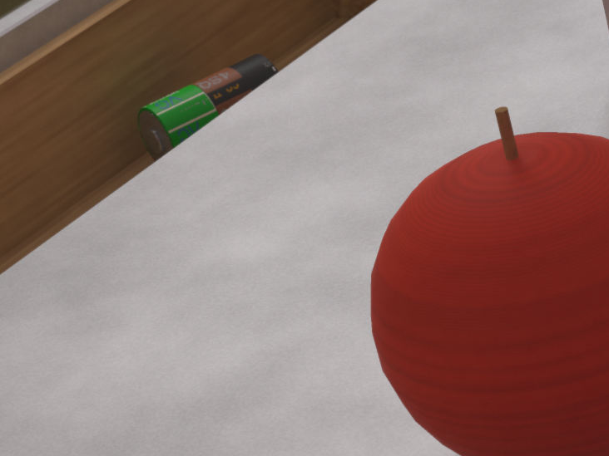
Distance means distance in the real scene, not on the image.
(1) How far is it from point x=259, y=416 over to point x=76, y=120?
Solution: 358mm
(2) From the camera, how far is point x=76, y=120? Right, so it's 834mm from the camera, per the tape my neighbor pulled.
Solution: 834mm
